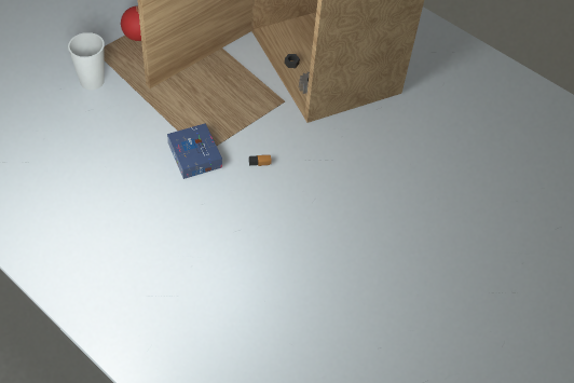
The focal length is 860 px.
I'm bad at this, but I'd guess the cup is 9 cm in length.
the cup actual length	11 cm
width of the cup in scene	6 cm
